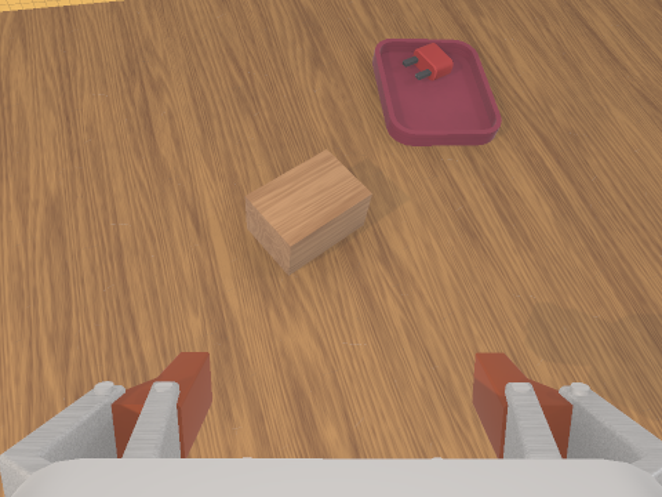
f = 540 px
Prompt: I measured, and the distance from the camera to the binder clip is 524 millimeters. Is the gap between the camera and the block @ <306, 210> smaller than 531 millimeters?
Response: yes

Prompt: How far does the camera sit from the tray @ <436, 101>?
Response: 550 millimeters

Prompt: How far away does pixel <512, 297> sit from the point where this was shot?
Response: 443 millimeters

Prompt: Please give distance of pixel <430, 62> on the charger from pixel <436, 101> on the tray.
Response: 41 millimeters

